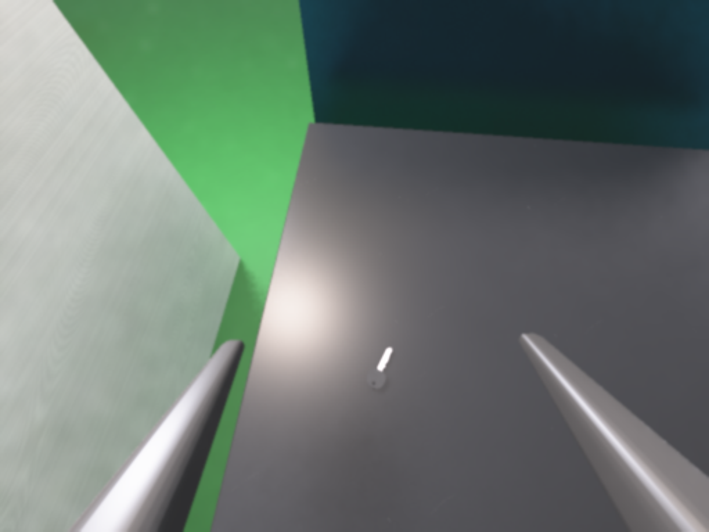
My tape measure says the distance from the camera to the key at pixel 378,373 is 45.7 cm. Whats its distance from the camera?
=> 45.7 cm
